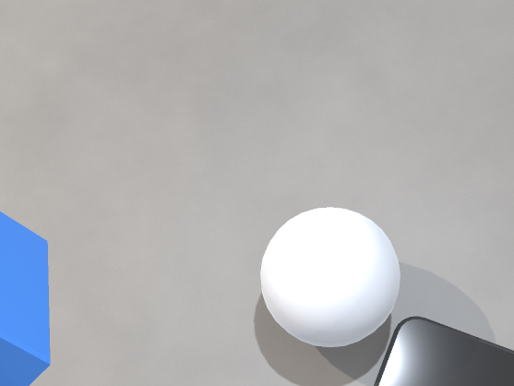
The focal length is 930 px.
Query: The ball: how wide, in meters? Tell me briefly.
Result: Measured across, the ball comes to 0.054 metres.
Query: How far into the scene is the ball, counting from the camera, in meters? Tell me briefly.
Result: The z-distance from the camera to the ball is 0.351 metres.
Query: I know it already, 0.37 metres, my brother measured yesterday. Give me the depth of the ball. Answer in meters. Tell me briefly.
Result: The ball sits 0.37 metres from the camera.
